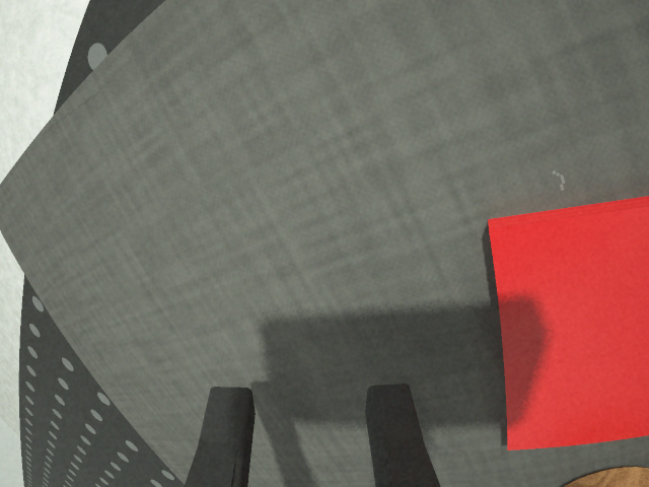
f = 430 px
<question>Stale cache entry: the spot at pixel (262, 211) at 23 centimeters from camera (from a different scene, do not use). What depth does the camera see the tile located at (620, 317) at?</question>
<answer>~6.9 centimeters</answer>
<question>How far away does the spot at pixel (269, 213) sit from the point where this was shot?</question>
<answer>~9 centimeters</answer>
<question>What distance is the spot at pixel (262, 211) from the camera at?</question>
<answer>~9 centimeters</answer>
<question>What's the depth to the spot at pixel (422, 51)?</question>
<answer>~6.6 centimeters</answer>
